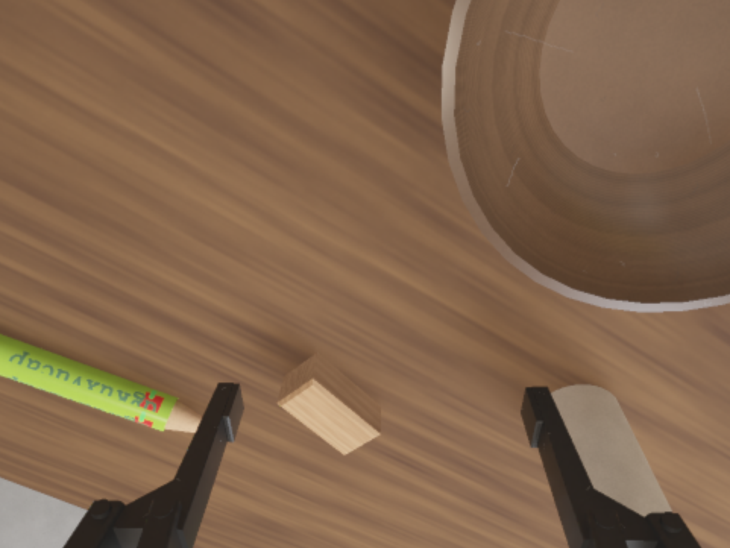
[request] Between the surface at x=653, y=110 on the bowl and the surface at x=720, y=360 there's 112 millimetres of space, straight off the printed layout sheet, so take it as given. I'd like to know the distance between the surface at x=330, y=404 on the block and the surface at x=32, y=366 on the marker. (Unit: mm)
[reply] around 121 millimetres
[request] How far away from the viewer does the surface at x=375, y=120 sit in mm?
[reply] around 169 millimetres
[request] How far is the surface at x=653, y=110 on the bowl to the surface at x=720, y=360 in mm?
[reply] 112 millimetres
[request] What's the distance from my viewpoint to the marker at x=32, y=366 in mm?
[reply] around 212 millimetres
